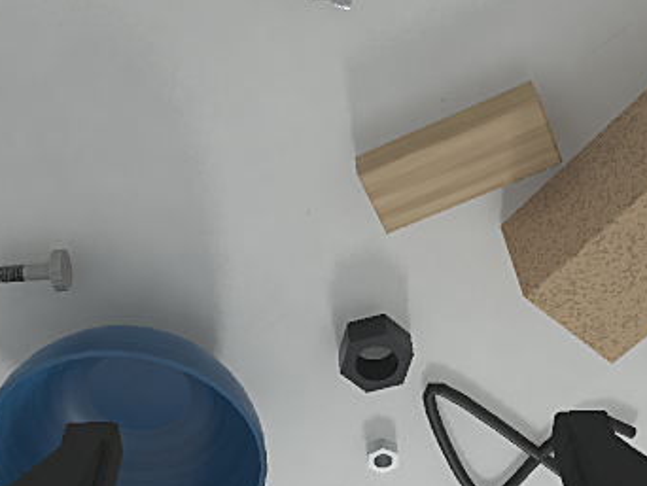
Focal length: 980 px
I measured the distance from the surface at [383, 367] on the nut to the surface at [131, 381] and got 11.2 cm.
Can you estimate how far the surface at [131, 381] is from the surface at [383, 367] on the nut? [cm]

11.2 cm.

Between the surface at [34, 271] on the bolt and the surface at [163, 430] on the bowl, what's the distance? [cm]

10.2 cm.

